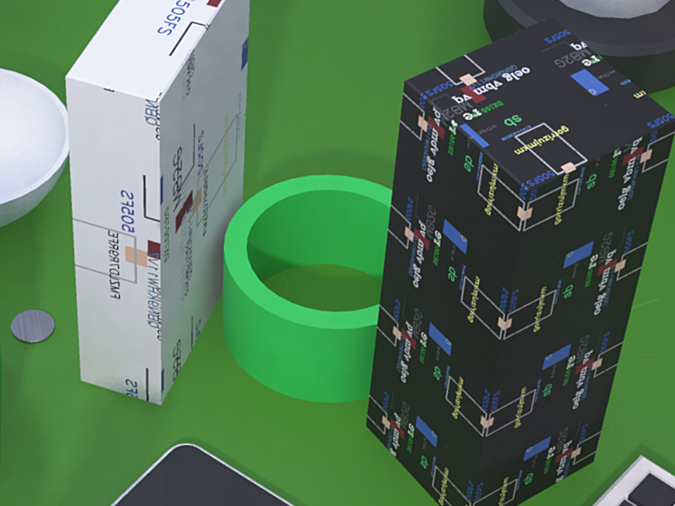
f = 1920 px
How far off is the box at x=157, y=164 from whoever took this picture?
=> 73.5cm
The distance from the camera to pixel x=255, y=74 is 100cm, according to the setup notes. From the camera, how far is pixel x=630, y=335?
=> 88.5cm
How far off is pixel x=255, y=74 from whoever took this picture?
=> 100cm
